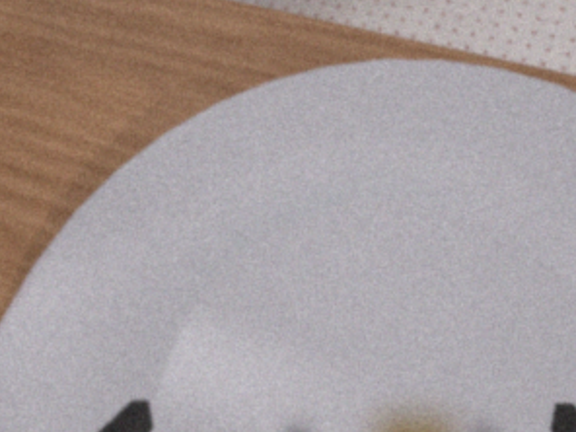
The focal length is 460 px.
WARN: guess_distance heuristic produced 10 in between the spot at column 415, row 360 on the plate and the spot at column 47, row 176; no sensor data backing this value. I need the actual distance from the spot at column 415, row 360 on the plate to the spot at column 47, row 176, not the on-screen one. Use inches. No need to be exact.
7 in.
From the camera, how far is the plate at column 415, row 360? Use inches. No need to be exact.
6 in.
